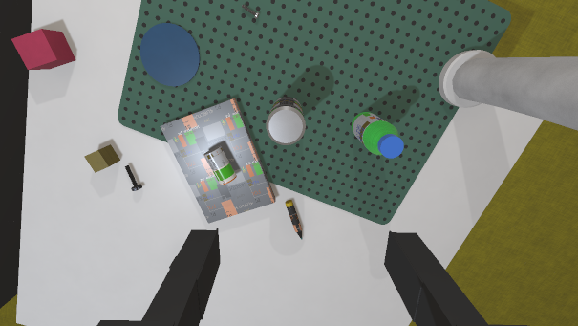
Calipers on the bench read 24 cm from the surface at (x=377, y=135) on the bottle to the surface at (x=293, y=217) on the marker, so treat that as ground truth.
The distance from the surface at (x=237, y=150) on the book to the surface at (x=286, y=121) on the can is 15.9 cm.
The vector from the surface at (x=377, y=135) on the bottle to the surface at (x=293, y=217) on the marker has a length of 24 cm.
